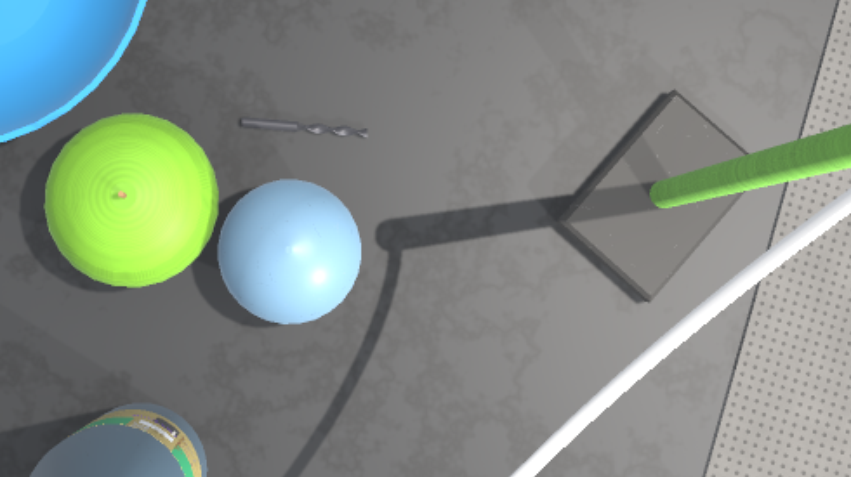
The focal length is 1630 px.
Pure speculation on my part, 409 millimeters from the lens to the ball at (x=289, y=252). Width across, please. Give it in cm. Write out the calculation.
Distance from the camera ~ 69.6 cm
Edges: (219, 252), (360, 252)
Apparent span = 360 - 219 = 141 px
Actual span = distance from the camera * apparent span / focal length = 69.6 * 141 / 1630 = 6.0 cm
